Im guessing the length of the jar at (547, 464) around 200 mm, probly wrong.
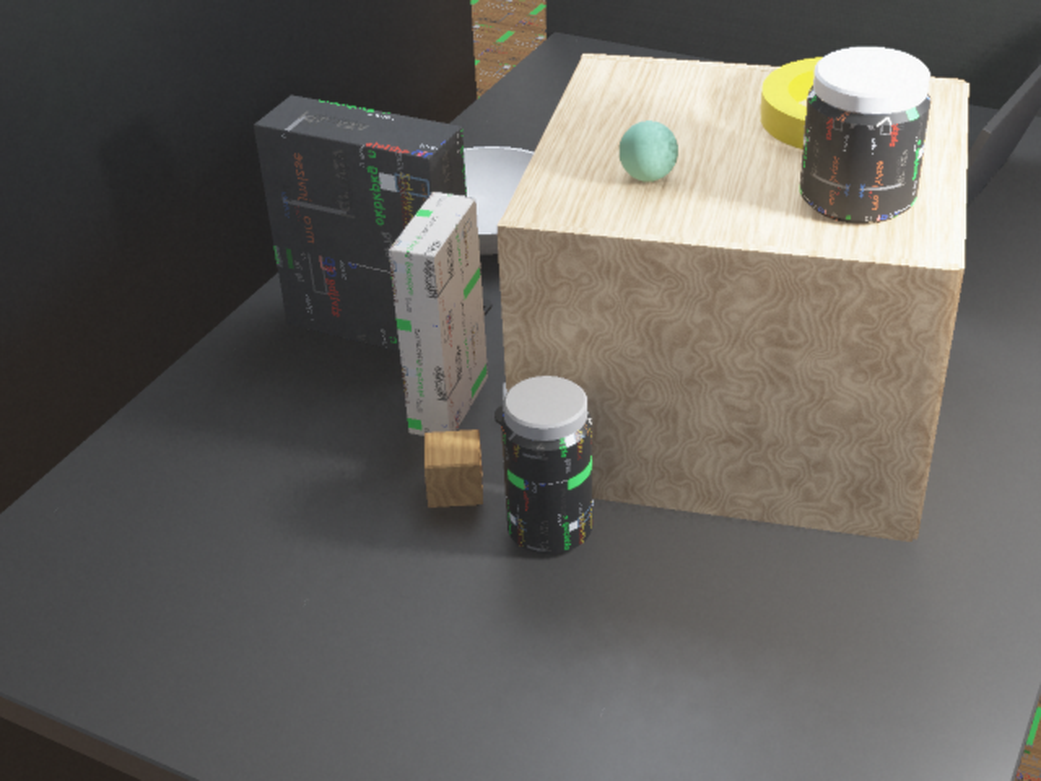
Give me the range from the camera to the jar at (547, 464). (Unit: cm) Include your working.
Physical size: about 13.4 cm
Edge pixels: (546, 376), (546, 554)
Apparent size = 554 - 376 = 178 px
Focal length: about 1450 px
Distance from the camera = focal length * physical size / apparent size = 1450 * 13.4 / 178 = 109.2 cm
